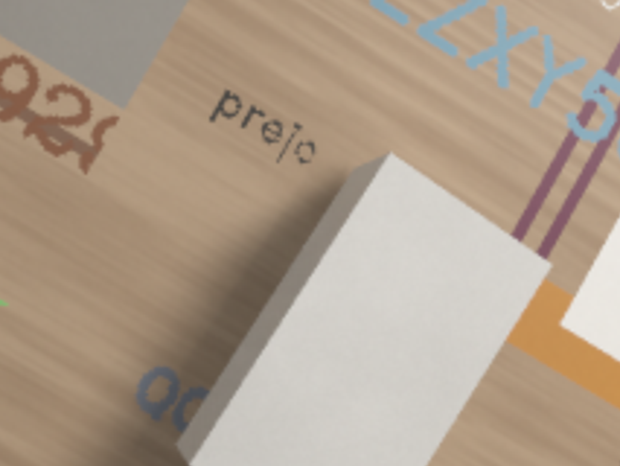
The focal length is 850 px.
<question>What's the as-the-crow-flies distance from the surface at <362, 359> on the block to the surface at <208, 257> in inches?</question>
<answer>1.9</answer>
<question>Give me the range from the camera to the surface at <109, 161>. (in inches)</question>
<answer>8.2</answer>
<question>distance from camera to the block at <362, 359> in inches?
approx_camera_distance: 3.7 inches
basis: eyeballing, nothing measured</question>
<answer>7.7</answer>
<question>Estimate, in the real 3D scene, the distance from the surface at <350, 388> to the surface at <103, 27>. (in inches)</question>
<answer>4.2</answer>
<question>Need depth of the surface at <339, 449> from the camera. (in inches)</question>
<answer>7.6</answer>
